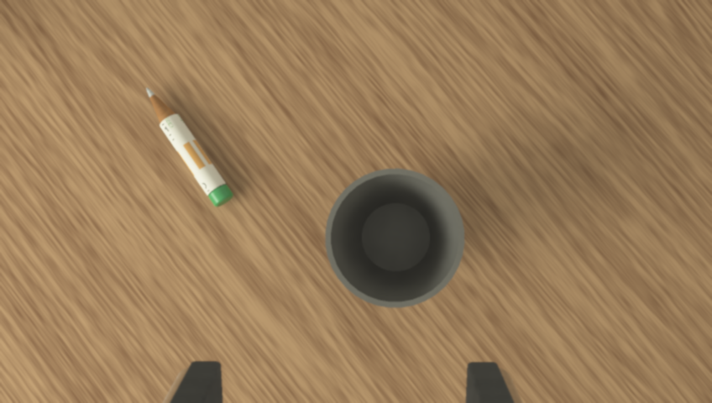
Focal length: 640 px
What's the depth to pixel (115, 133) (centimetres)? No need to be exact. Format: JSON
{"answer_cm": 44}
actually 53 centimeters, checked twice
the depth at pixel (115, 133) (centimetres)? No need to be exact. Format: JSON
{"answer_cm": 53}
